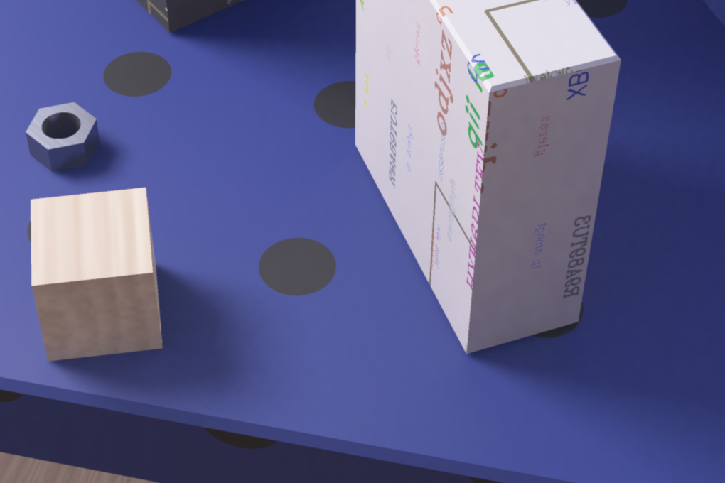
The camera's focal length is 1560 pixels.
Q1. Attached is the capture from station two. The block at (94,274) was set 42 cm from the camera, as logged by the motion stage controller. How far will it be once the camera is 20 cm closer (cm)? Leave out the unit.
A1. 22

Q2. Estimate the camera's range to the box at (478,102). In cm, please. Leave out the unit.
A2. 37.8

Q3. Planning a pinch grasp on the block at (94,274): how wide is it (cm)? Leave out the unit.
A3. 3.3

